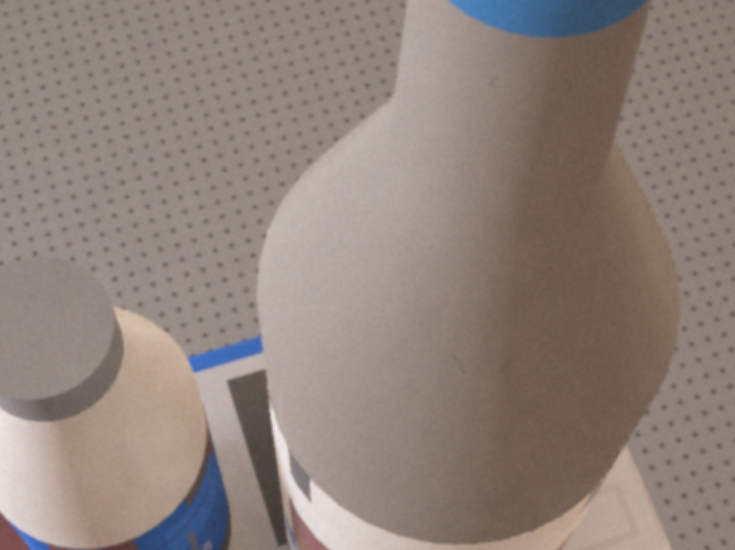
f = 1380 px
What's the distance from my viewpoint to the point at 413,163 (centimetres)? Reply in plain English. The camera is 19 cm from the point at 413,163.
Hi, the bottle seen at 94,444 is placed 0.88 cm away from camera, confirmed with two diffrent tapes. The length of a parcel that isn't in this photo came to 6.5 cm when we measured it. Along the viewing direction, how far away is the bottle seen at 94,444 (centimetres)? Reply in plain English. I think there's been a mix-up: it looks like 28 cm, not 0.88 cm.
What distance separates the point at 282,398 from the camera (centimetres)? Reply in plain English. It's 25 cm away.
